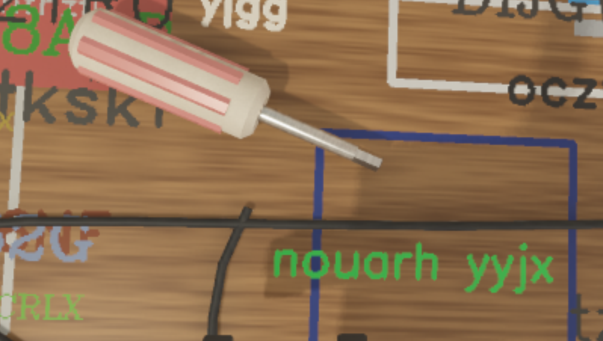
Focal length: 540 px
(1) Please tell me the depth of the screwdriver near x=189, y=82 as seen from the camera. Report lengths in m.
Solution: 0.177
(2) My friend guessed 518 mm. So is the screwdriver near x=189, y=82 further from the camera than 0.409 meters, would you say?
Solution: no
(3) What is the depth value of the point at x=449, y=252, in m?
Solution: 0.204
